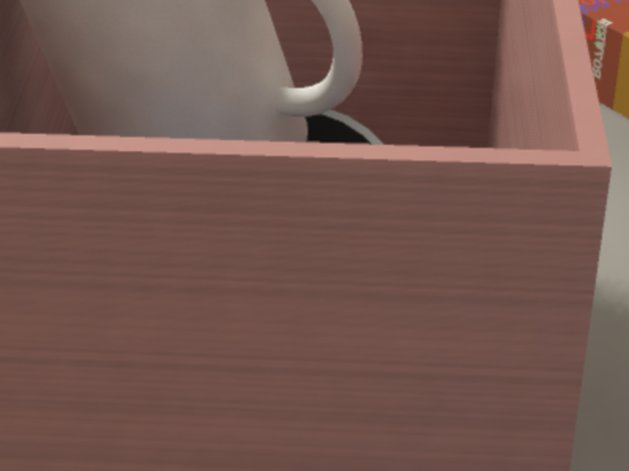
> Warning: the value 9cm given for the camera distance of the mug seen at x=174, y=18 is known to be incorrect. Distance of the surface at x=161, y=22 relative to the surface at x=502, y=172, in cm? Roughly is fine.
About 16cm apart.
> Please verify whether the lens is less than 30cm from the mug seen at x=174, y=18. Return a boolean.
false
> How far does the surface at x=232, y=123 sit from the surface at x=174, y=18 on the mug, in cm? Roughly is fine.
roughly 5cm
